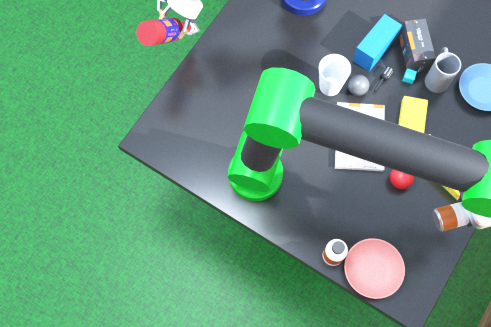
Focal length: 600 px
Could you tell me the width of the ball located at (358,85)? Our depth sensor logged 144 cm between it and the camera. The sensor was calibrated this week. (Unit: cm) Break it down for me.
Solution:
Distance from the camera ≈ 144.0 cm (as stated)
Edge pixels: (348, 85), (369, 85)
Apparent size = 369 - 348 = 21 px
True size = distance from the camera * apparent size / focal length = 144.0 * 21 / 600 = 5.0 cm
